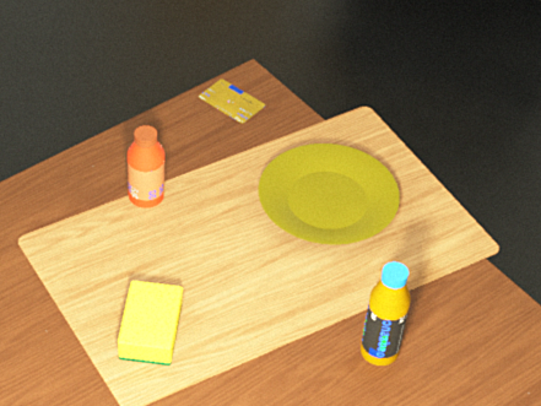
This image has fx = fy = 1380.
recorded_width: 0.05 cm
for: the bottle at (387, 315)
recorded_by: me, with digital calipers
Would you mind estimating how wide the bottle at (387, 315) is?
Roughly 0.05 metres. The 0.05 cm figure must have the wrong number or unit.
